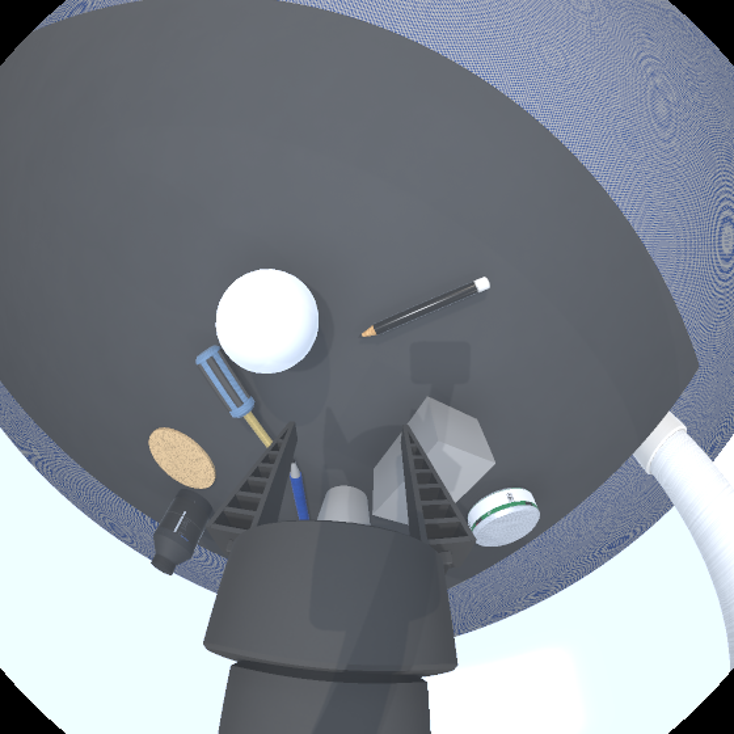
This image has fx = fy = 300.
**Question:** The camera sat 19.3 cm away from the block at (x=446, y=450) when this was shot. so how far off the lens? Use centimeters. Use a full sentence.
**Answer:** The distance from the camera to the block at (x=446, y=450) is 19.3 cm.

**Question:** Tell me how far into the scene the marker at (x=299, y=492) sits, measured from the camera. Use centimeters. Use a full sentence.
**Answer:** Along the camera's viewing axis, the marker at (x=299, y=492) is 28.6 cm out.

